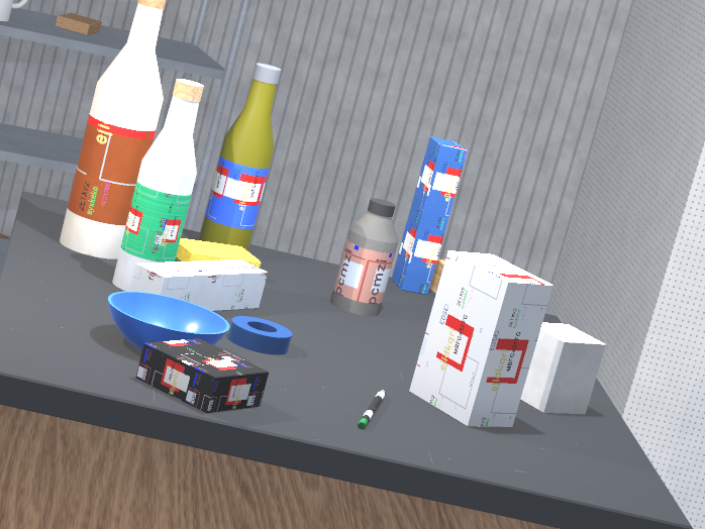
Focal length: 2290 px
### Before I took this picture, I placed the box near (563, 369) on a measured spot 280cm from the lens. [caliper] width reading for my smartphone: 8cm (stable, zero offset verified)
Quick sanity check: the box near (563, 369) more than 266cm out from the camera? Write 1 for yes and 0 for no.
1

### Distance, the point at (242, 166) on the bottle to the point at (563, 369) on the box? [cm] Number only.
58

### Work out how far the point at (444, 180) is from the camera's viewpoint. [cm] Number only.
322

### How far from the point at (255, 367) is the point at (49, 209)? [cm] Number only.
76

